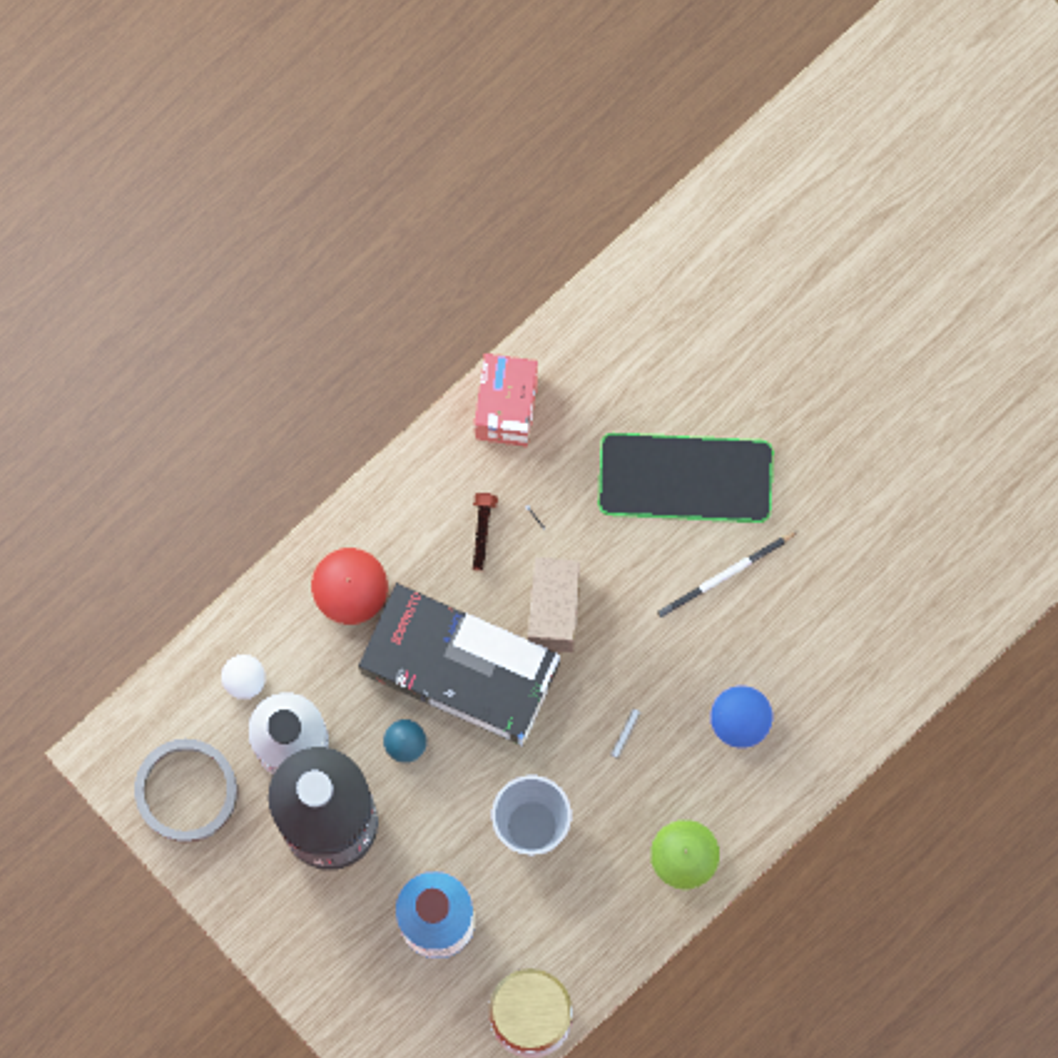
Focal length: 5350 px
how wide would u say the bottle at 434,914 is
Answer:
approximately 7 cm
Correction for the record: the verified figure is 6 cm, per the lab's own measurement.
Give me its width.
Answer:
6 cm
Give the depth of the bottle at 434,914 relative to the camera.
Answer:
approximately 425 cm
